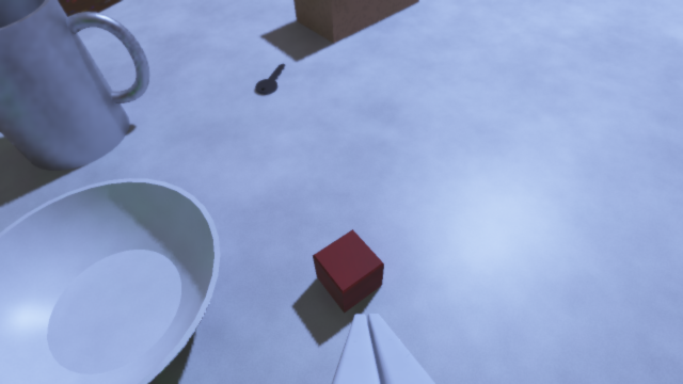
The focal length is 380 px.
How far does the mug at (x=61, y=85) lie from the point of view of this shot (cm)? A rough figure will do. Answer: 26
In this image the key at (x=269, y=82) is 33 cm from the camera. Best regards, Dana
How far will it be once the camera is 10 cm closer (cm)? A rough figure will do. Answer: 23
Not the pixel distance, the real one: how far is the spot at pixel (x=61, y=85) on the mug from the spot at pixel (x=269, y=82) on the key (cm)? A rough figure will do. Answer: 15
